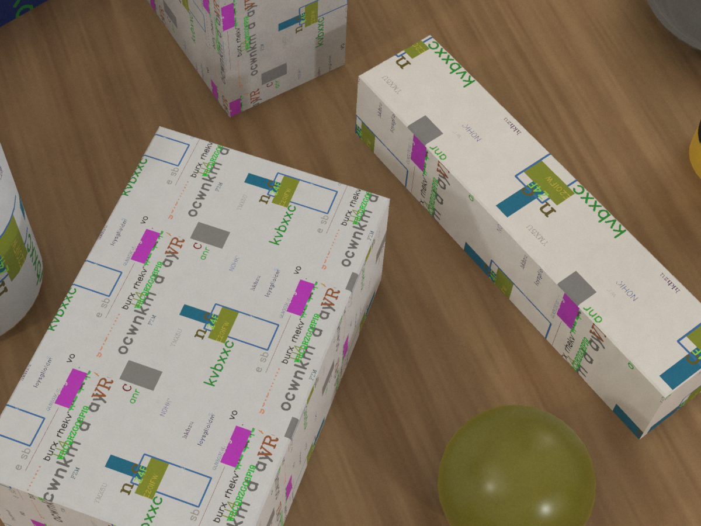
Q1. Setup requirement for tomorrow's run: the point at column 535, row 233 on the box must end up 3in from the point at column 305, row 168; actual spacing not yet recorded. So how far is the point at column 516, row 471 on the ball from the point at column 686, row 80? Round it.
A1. 10in.

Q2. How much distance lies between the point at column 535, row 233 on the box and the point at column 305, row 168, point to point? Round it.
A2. 5in.

